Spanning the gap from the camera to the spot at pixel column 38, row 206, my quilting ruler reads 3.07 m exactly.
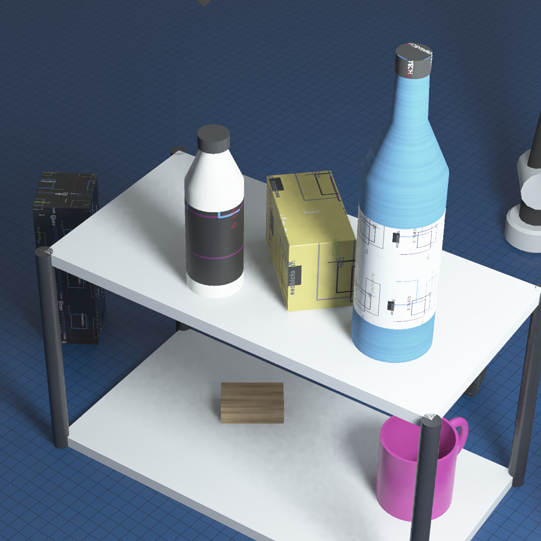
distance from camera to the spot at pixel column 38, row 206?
3.07 m

